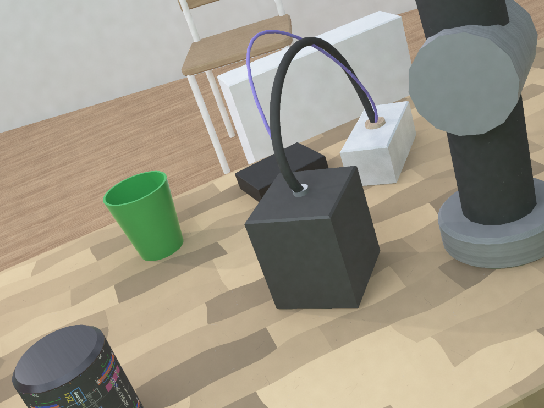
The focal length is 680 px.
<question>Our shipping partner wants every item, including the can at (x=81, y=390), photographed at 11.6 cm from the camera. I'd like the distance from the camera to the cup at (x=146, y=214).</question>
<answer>80.5 cm</answer>
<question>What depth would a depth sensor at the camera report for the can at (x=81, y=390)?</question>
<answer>50.8 cm</answer>
